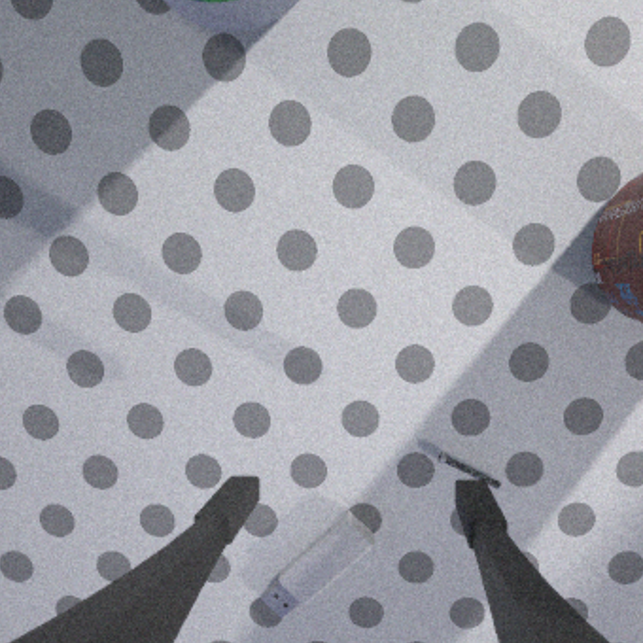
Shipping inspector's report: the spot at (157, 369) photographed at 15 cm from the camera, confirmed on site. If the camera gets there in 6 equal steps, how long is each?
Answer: 2.5 cm
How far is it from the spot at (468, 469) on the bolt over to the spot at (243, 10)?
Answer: approx. 14.5 cm
